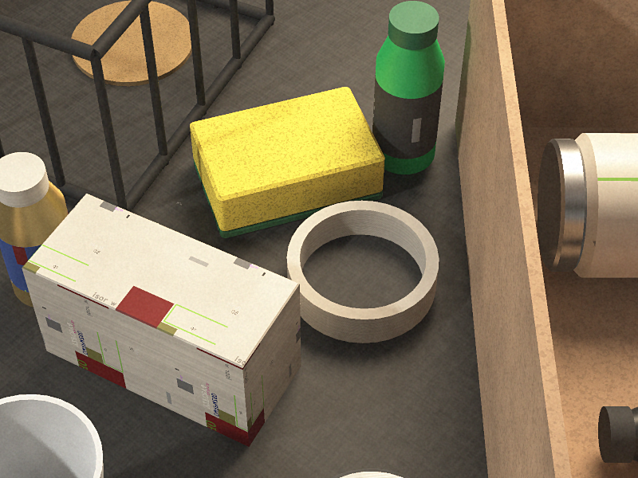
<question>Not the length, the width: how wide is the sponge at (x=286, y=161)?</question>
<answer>The true width of the sponge at (x=286, y=161) is 0.079 metres.</answer>
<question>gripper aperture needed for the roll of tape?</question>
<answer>The span of the roll of tape from edge to edge is 0.089 metres.</answer>
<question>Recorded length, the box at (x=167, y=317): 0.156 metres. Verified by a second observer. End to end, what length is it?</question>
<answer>The span of the box at (x=167, y=317) along its longest direction is 0.156 metres.</answer>
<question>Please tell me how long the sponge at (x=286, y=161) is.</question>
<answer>The longest visible dimension of the sponge at (x=286, y=161) is 0.11 metres.</answer>
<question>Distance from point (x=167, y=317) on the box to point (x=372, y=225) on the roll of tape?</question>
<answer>From point (x=372, y=225) on the roll of tape to point (x=167, y=317) on the box it is 0.175 metres.</answer>
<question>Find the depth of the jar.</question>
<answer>The camera sees the jar at a depth of 0.673 metres.</answer>
